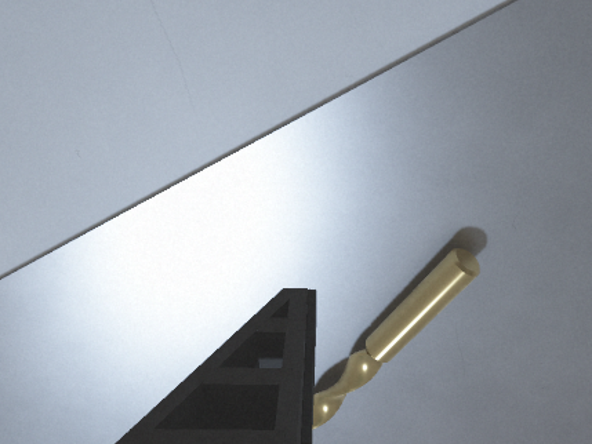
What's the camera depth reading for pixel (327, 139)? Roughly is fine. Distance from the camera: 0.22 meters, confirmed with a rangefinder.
0.22 meters
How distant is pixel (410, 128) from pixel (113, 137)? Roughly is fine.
approximately 0.09 meters
